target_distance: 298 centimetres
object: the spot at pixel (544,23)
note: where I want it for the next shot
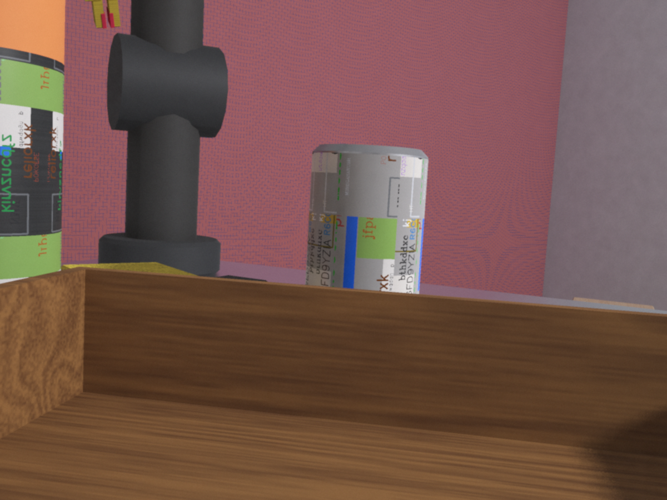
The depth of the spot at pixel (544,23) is 393.9 centimetres.
